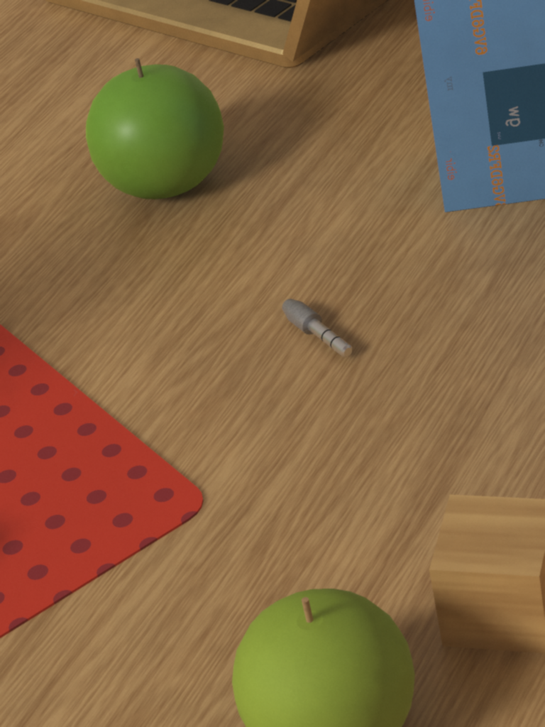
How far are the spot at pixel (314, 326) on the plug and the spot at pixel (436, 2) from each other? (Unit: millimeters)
161
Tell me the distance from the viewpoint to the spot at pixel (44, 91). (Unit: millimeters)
1130
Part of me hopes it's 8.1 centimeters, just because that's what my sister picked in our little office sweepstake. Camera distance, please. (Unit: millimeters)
1130
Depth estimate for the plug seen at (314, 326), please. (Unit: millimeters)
885
